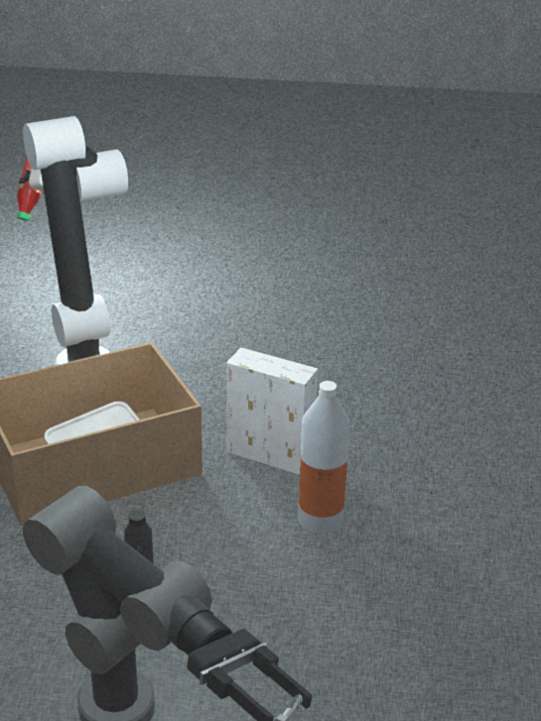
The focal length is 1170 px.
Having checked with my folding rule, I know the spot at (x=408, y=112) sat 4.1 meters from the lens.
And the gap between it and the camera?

Seen from the camera, the spot at (x=408, y=112) lies at a depth of 4.1 meters.

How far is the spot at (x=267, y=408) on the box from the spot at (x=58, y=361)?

Going straight from the spot at (x=267, y=408) on the box to the spot at (x=58, y=361) covers 0.59 meters.

